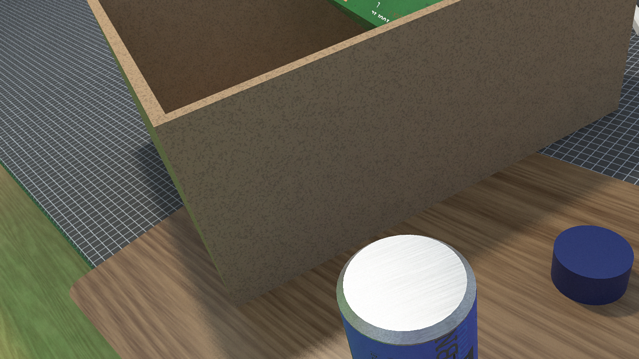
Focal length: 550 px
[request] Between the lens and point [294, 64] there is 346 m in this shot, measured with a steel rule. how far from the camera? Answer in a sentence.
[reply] About 346 millimeters, going by the photo. Is 346 m a typo?
